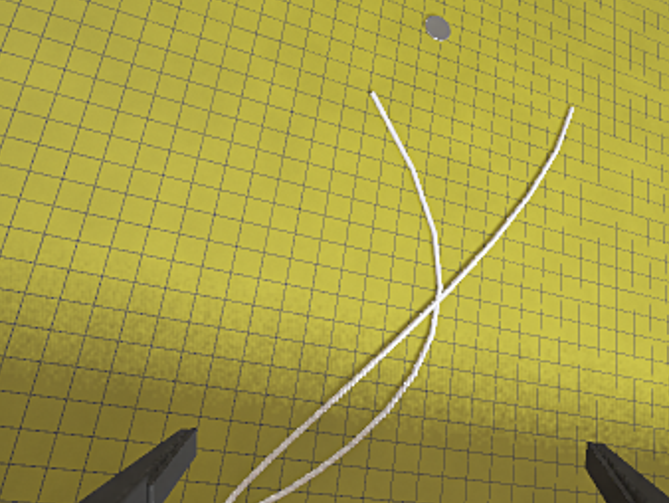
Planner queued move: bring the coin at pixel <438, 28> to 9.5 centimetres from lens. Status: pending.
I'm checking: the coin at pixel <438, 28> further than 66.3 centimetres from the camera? Nope
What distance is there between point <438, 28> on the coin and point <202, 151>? Approx. 23.7 centimetres
